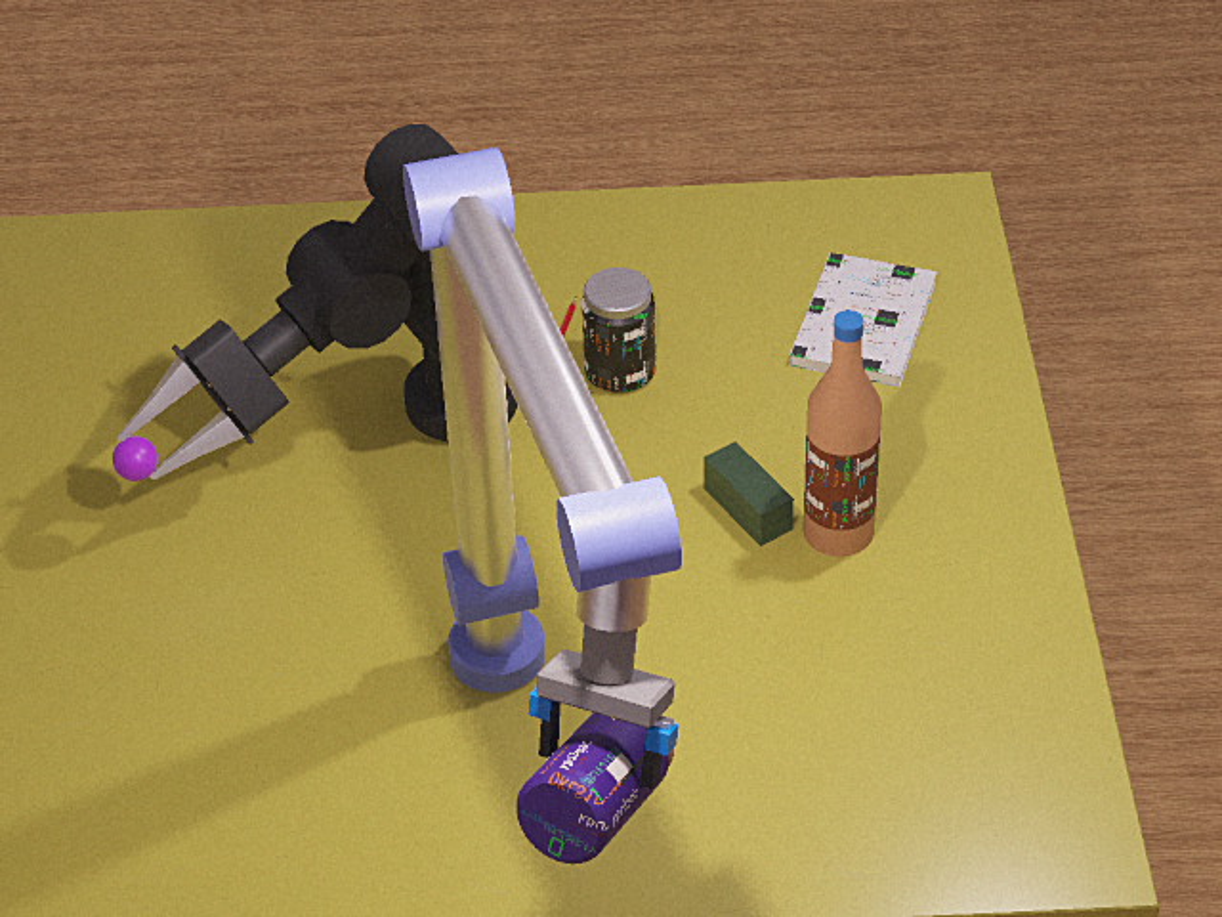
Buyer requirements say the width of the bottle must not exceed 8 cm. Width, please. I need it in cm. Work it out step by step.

Depth ~ 261.7 cm
Opposite edges: (806, 430), (878, 434)
Size in pixels = sqrt((878 - 806)**2 + (434 - 430)**2) = 72 px
Focal length ~ 2570 px
True size = depth * size in pixels / focal length = 261.7 * 72 / 2570 = 7.3 cm
